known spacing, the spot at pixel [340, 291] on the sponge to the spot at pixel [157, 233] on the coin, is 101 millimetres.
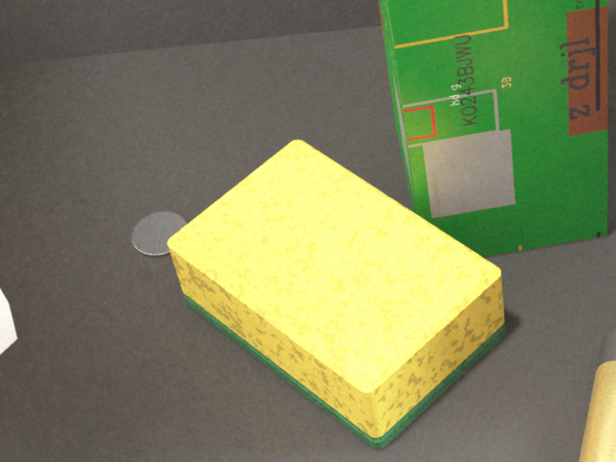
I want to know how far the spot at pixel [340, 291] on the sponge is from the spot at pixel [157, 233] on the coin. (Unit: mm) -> 101
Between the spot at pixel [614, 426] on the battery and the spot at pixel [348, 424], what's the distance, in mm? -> 87
